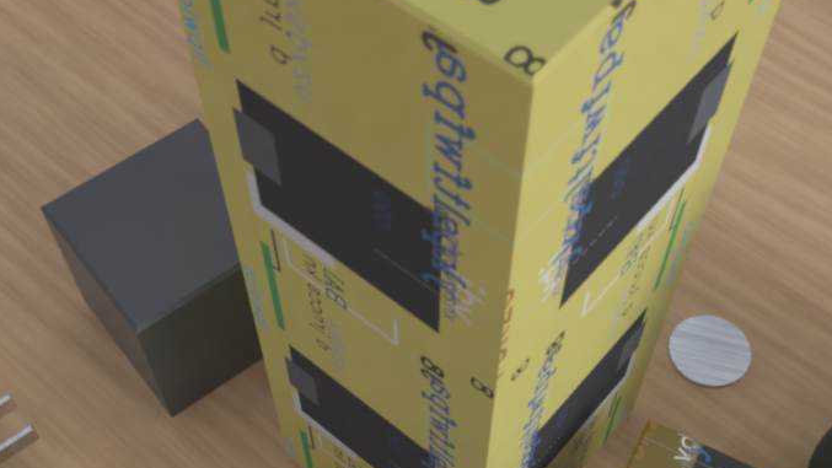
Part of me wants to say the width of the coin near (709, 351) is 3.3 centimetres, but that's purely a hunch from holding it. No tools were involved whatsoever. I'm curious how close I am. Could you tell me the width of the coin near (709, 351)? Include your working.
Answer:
Distance ≈ 34.3 cm
Edge pixels: (670, 339), (748, 365)
Apparent size = √((748 - 670)² + (365 - 339)²) = 82 px
Focal length ≈ 1140 px
Physical size = distance · apparent size / focal length = 34.3 · 82 / 1140 = 2.5 cm
